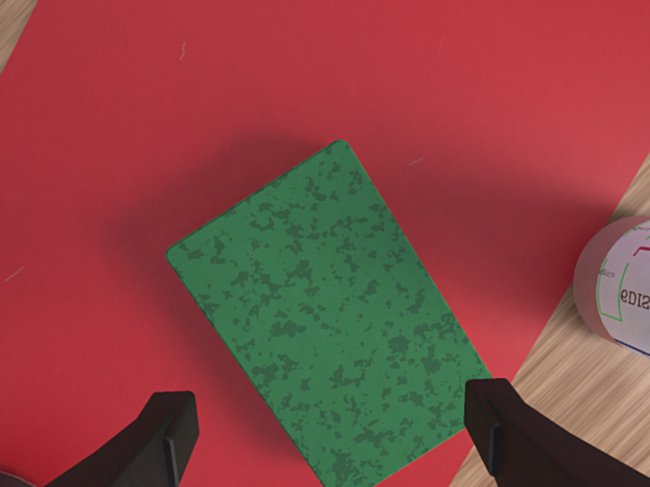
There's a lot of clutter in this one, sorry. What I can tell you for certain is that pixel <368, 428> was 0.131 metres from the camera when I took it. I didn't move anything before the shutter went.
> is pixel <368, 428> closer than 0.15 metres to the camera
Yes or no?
Yes.
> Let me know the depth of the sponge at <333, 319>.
About 0.127 metres.
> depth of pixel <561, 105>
About 0.145 metres.
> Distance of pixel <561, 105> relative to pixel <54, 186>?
About 0.161 metres.
